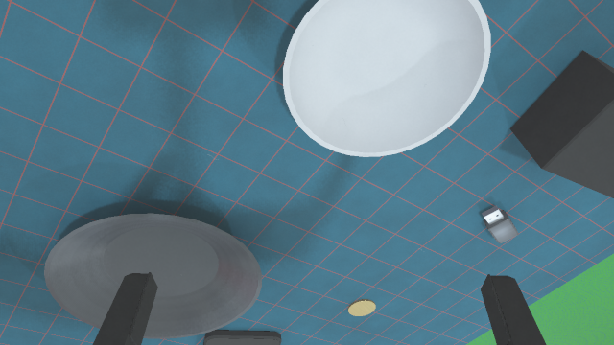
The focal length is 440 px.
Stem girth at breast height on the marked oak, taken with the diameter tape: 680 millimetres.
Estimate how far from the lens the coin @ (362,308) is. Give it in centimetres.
40.1
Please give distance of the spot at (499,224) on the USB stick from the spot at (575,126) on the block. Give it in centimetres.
11
